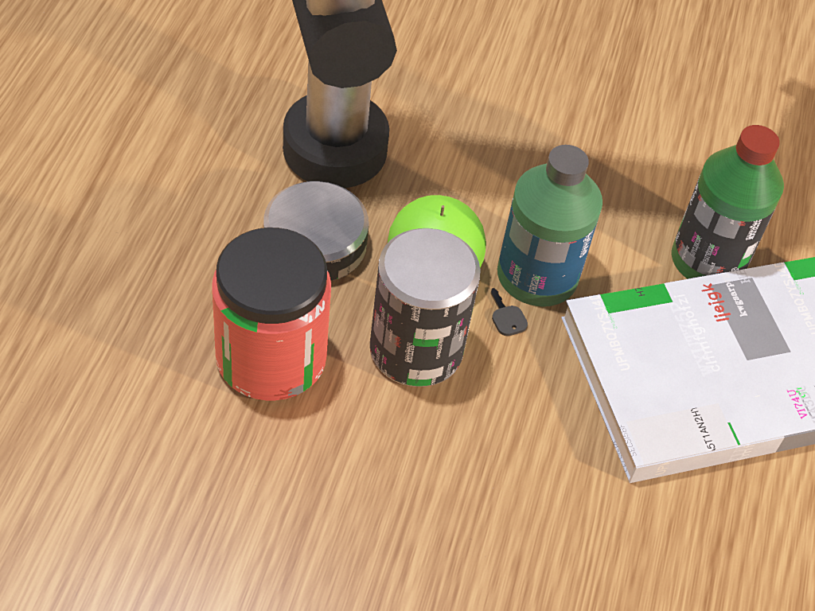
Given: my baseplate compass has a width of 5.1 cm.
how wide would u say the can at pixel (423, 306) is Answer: Just about 7.2 cm.
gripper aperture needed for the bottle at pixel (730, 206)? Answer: About 6.4 cm across.
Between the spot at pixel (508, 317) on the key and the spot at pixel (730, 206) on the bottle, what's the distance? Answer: My estimate is 19.4 cm.
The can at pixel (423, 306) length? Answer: It's 12.6 cm long.
